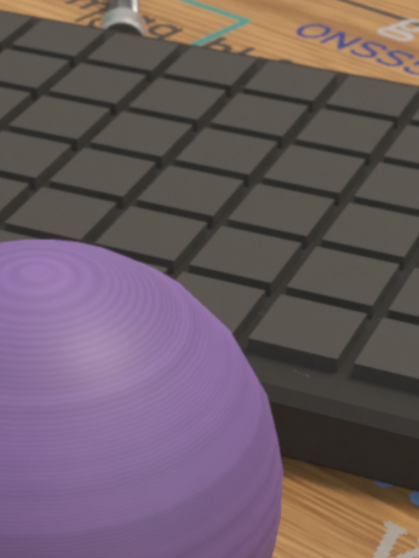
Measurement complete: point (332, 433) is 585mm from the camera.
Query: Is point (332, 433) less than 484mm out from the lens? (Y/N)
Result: N
